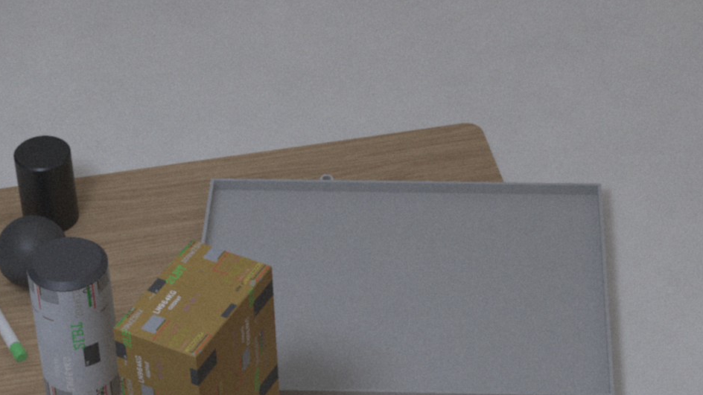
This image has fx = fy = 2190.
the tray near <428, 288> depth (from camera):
159 centimeters
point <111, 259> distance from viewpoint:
162 centimeters
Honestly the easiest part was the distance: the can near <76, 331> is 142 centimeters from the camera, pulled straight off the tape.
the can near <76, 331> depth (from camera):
142 centimeters
